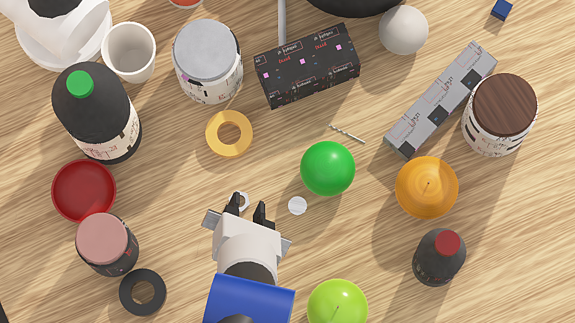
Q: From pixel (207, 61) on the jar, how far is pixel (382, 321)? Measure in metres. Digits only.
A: 0.41
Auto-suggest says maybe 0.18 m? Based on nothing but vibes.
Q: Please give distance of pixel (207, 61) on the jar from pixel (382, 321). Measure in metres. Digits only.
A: 0.41
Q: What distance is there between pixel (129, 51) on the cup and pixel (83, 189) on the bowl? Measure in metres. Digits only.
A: 0.2
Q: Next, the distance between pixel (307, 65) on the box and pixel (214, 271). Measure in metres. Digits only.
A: 0.3
